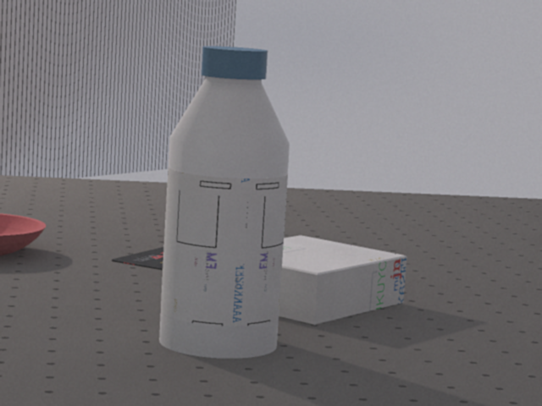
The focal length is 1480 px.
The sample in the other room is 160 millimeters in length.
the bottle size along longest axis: 140 millimeters
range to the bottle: 662 millimeters
